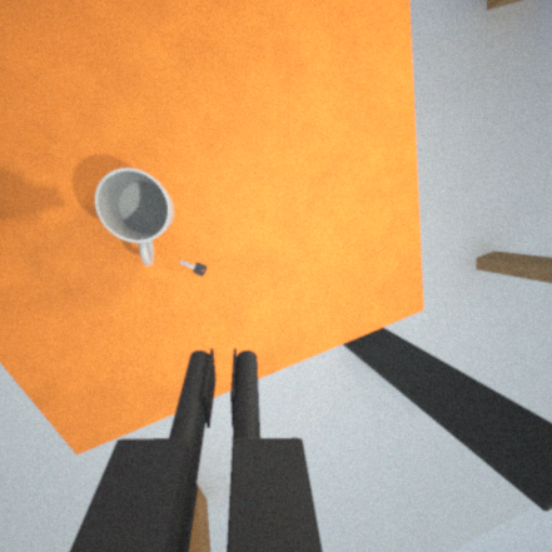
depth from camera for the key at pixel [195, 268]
Its depth is about 434 mm.
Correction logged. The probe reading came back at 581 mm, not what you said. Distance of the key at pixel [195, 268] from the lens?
It's 581 mm.
